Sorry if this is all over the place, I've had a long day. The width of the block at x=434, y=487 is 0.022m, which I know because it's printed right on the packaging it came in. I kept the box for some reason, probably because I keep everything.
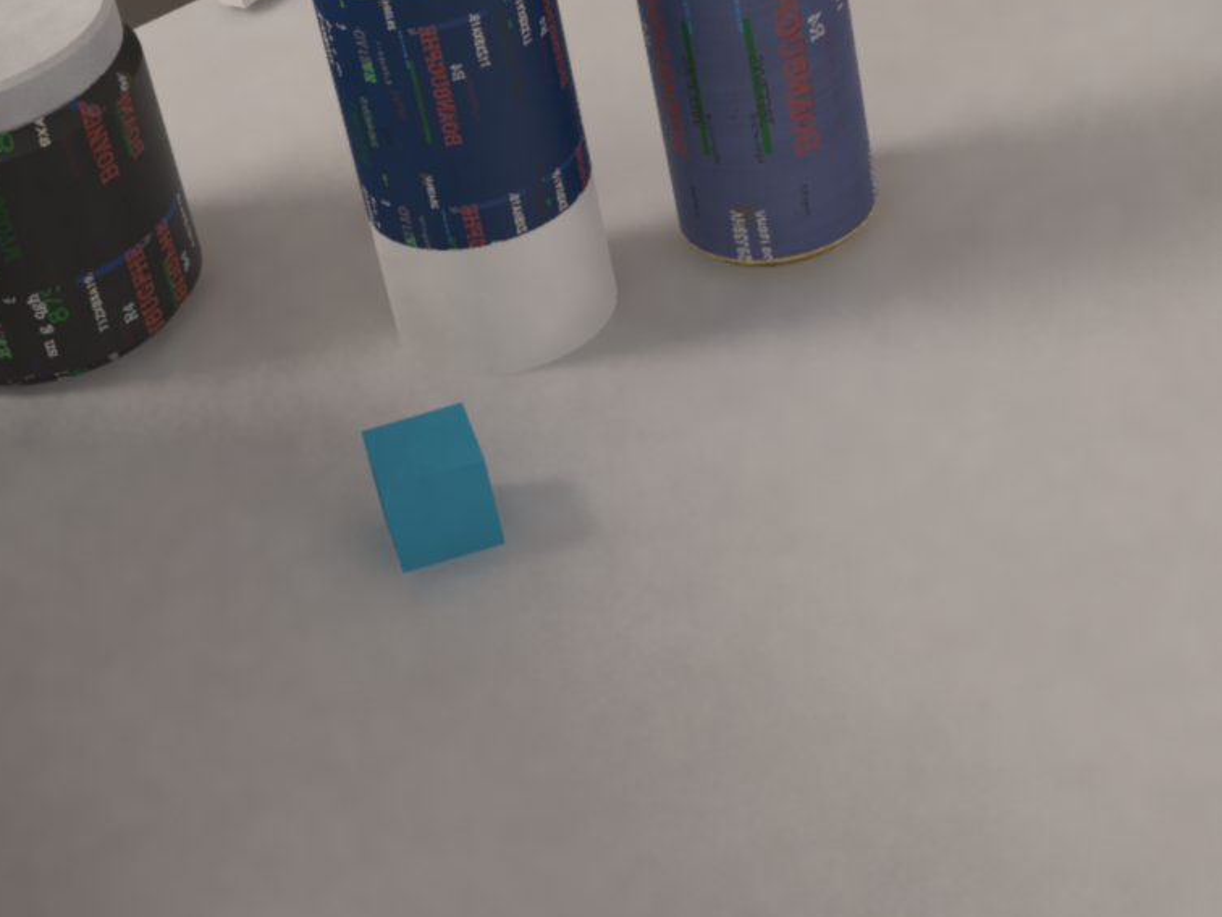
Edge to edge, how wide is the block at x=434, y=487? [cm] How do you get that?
Physical span ≈ 2.2 cm (from the question)
There's nothing to calculate: the width is 2.2 cm.
